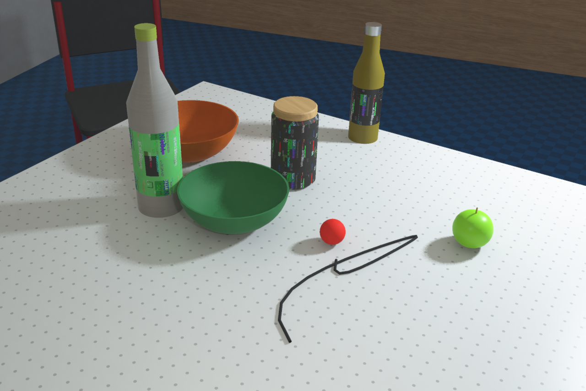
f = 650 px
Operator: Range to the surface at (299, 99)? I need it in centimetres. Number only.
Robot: 111.2
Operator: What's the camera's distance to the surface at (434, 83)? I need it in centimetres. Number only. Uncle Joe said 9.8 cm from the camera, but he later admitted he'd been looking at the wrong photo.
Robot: 408.9
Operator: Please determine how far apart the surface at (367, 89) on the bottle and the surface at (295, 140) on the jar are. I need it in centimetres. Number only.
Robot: 23.4
